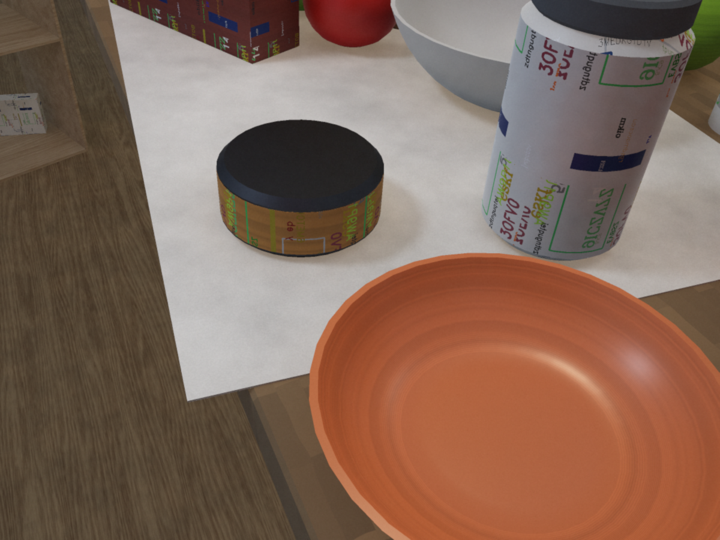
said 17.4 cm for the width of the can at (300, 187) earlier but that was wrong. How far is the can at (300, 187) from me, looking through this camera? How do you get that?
Actual span ≈ 8.1 cm
Endpoints: (218, 188), (382, 188)
Span in the image = 382 - 218 = 164 px
Focal length ≈ 670 px
Depth = focal length * actual span / span in the image = 670 * 8.1 / 164 = 33.1 cm
